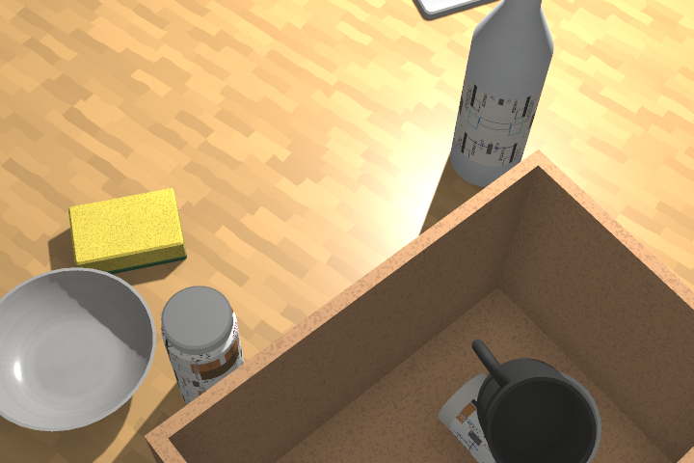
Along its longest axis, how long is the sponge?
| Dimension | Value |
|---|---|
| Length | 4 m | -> It looks closer to 4 inches, so I'd double-check that 4 m.
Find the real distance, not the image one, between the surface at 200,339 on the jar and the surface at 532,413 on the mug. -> 11 inches
